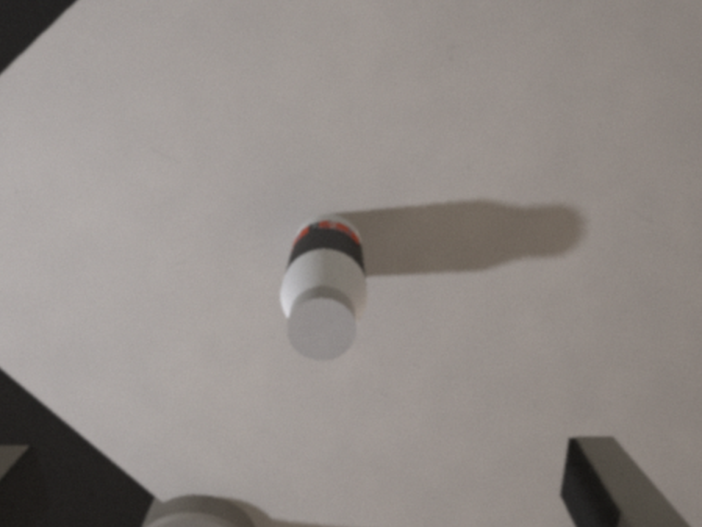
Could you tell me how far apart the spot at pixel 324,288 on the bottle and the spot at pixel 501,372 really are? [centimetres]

18.9 cm

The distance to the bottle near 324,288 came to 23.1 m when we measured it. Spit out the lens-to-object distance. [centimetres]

It looks closer to 23.1 cm, so I'd double-check that 23.1 m.

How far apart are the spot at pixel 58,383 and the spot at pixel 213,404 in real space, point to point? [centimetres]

10.4 cm

